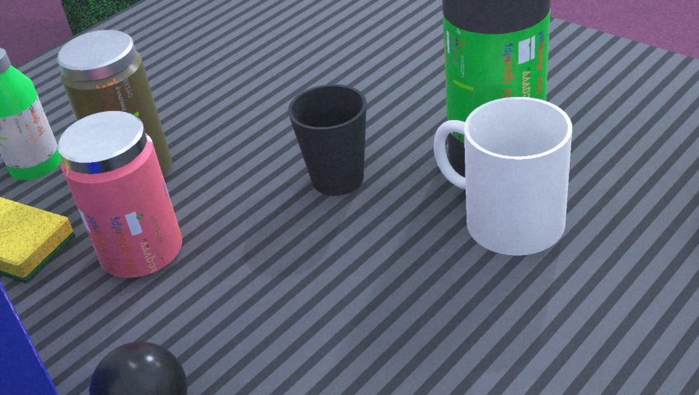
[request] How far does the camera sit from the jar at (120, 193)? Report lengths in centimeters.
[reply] 68.1cm
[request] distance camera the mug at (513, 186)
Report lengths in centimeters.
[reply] 67cm
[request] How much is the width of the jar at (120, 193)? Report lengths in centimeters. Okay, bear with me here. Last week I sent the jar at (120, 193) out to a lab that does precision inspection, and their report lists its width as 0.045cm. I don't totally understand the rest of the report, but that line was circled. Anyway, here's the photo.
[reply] About 7.1cm, going by the photo. Is 0.045cm a typo?
